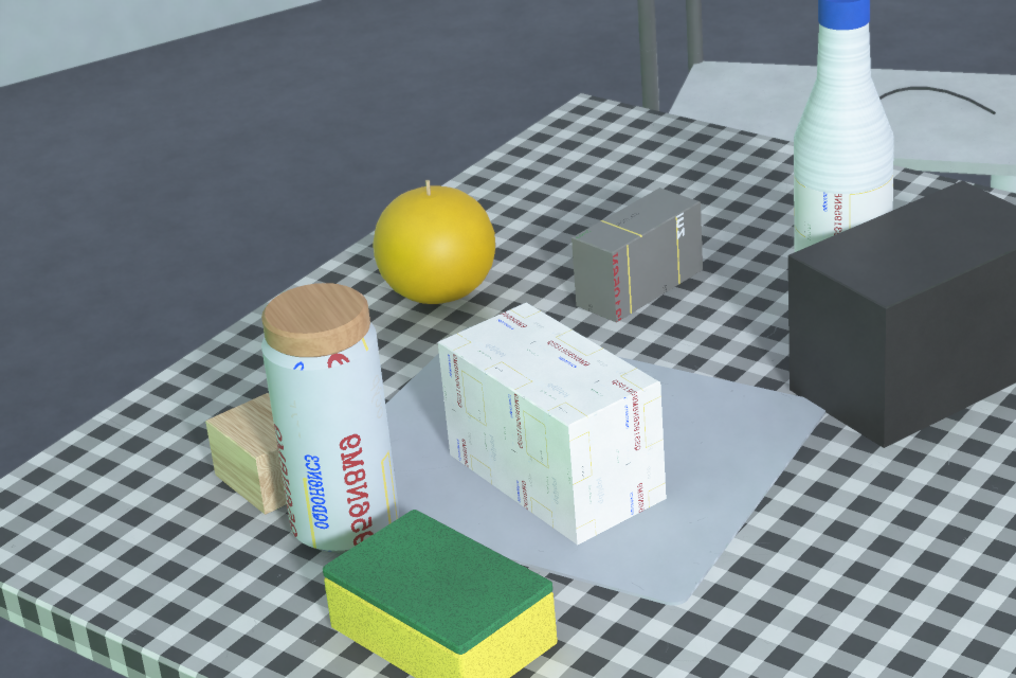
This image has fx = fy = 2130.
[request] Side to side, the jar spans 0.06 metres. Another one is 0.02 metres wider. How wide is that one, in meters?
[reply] Going by the figure you gave, it's 0.08 metres.
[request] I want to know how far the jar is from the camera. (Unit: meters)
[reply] The depth is 1.113 metres.
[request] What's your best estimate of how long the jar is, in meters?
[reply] It's 0.145 metres long.
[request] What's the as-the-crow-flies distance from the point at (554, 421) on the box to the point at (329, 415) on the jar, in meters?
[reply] It comes to 0.118 metres.
